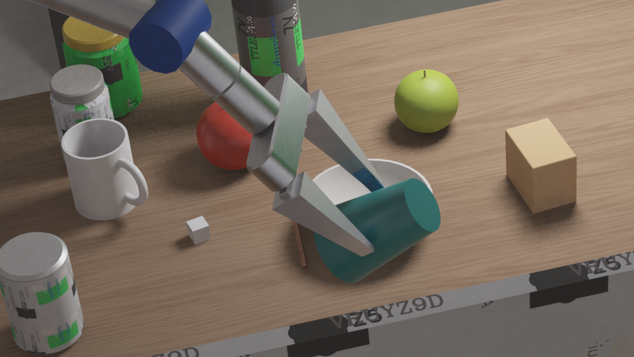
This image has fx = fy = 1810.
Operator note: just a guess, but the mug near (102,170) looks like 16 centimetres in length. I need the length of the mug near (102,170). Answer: 11 centimetres
